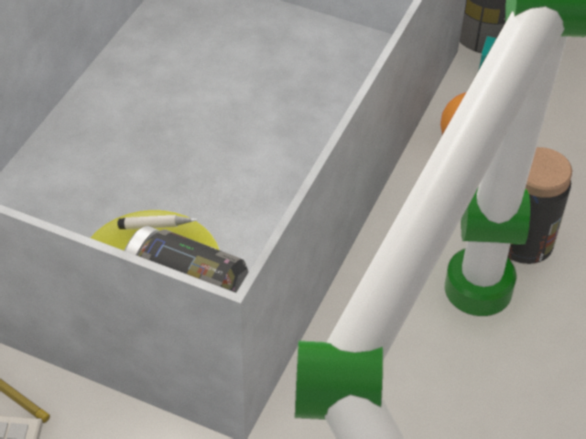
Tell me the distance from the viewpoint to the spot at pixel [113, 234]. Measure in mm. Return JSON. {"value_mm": 1258}
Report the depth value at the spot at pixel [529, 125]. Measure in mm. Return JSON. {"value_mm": 1006}
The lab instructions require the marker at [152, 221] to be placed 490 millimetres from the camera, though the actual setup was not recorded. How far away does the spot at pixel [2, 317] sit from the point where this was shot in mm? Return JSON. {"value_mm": 1147}
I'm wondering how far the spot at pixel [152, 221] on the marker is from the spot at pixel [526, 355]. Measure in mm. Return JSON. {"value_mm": 403}
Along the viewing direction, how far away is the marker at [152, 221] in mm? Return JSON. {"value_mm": 1244}
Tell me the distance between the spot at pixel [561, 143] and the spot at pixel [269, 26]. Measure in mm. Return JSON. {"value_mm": 388}
